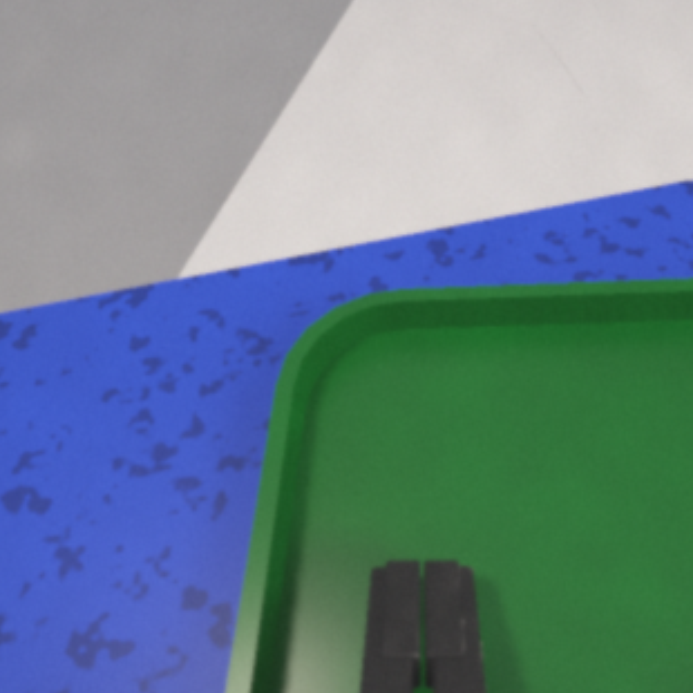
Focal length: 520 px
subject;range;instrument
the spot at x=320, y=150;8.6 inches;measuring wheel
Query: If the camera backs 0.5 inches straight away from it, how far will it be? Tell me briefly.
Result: That comes to 9.1 inches.
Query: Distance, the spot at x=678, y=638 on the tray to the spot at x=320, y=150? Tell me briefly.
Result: It comes to 7.8 inches.
